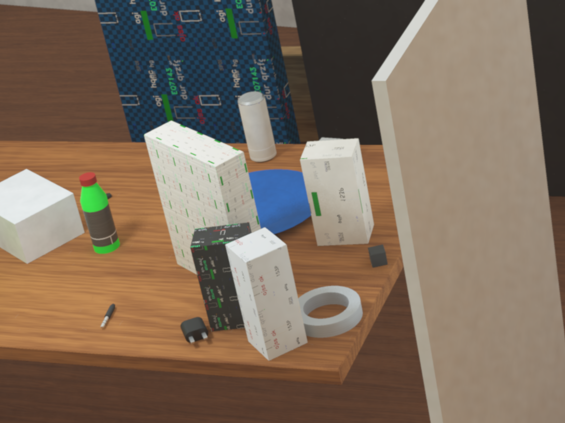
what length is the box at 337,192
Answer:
roughly 0.19 m
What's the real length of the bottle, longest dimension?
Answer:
roughly 0.16 m
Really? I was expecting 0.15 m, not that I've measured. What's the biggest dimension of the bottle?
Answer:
roughly 0.16 m
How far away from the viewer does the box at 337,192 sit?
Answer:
roughly 2.67 m
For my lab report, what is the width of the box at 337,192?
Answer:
roughly 0.1 m
